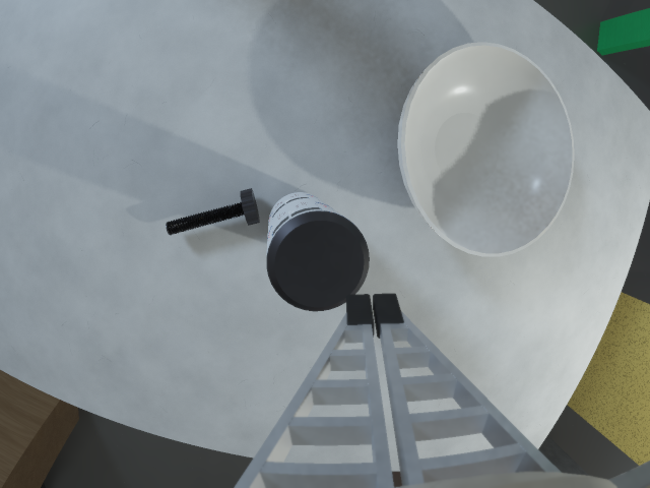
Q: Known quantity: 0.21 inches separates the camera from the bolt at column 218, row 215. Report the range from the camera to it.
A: I think there's been a mix-up: it looks like 10.7 inches, not 0.21 inches.
